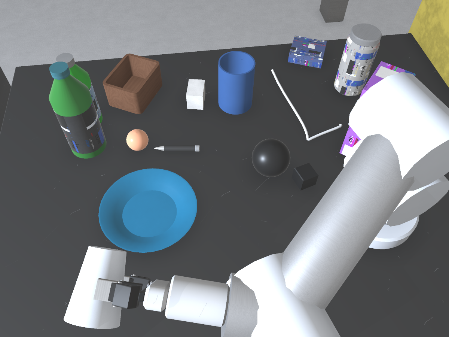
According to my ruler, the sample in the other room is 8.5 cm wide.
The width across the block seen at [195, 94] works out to 3.9 cm.
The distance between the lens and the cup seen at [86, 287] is 50 cm.
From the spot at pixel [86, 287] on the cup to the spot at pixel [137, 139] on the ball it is 35.5 cm.
